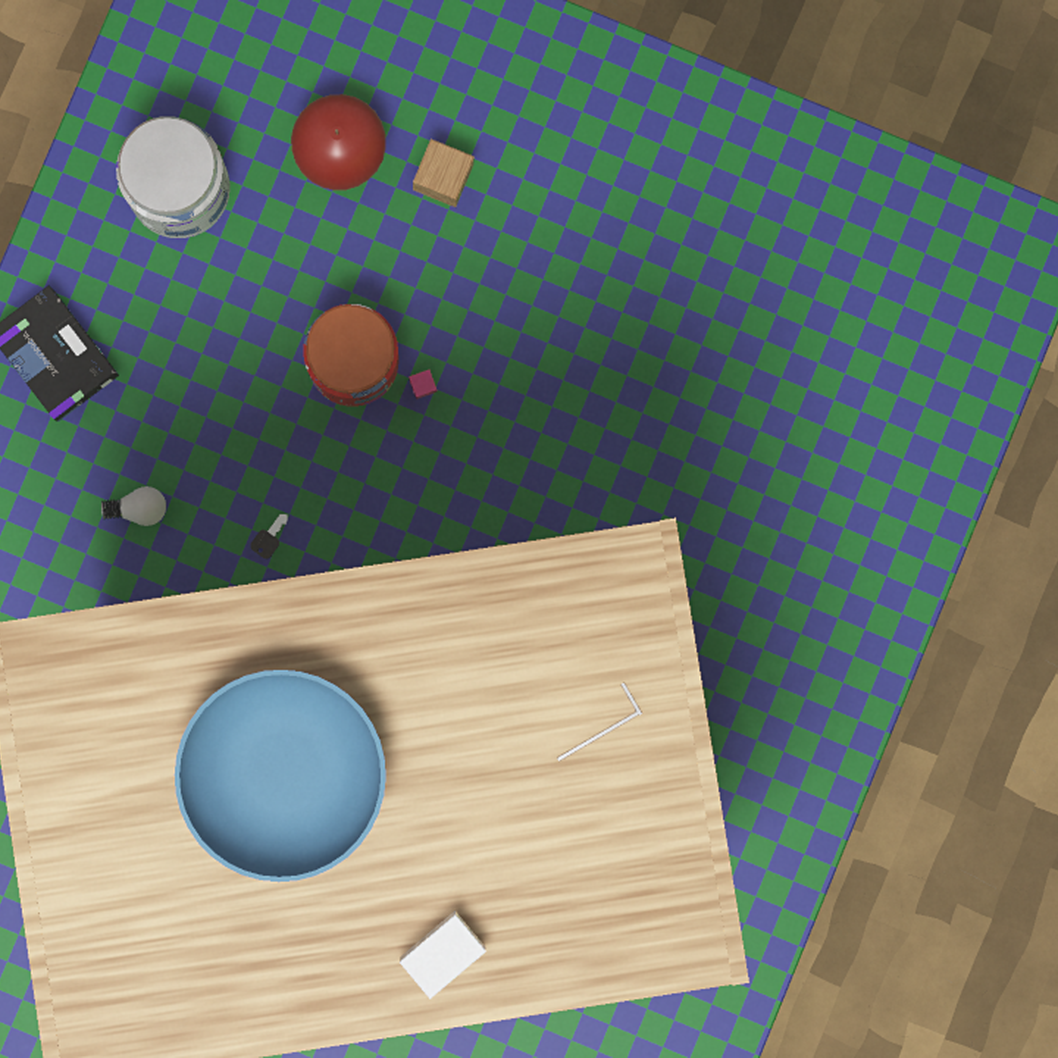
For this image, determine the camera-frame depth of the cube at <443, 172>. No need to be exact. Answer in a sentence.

Relative to the camera, the cube at <443, 172> sits at a depth of 207 cm.

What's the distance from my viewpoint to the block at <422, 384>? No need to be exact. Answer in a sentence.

Seen from the camera, the block at <422, 384> lies at a depth of 208 cm.

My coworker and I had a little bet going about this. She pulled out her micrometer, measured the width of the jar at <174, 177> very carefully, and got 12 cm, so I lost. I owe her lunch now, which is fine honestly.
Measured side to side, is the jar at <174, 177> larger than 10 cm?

Yes.

